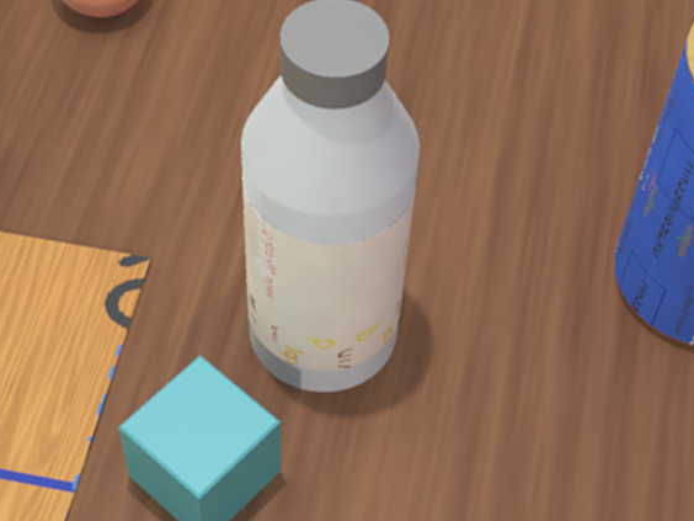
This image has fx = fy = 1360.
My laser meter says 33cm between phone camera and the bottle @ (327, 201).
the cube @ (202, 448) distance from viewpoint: 35.8cm
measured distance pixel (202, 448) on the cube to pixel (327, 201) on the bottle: 7.7cm
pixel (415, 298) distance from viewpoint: 42.4cm
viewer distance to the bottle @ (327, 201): 33cm
